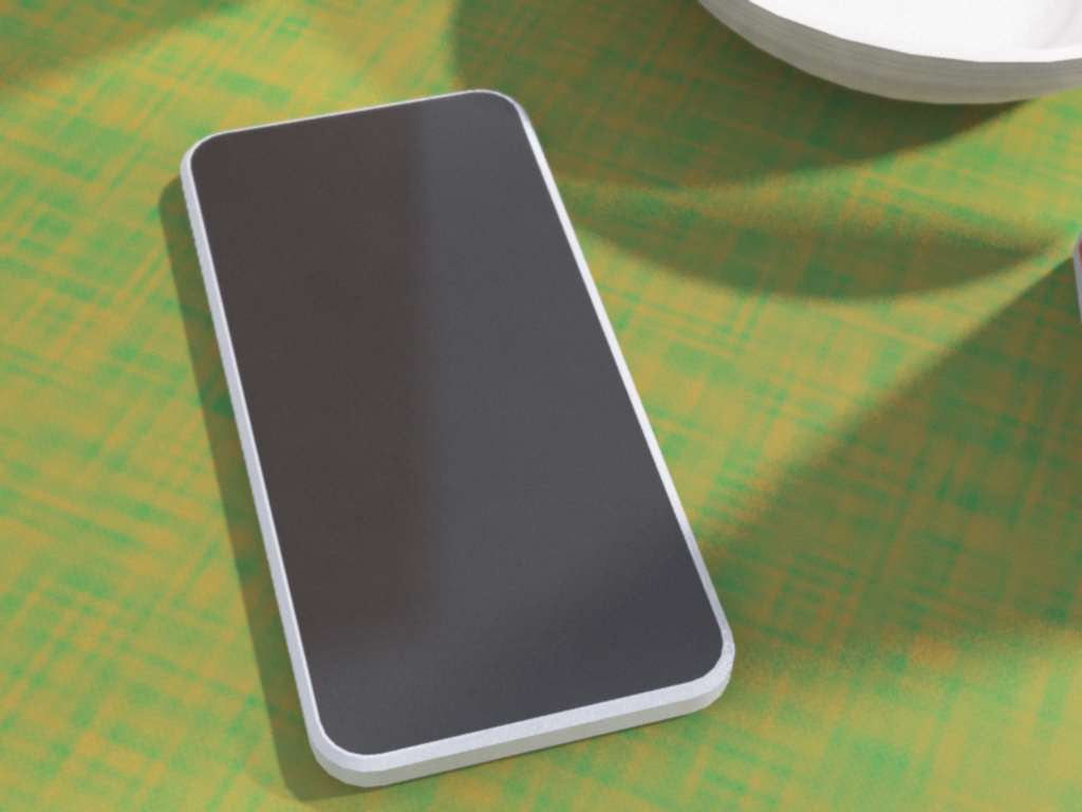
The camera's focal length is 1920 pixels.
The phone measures 70 millimeters across.
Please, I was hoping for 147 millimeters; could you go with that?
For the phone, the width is 70 millimeters.
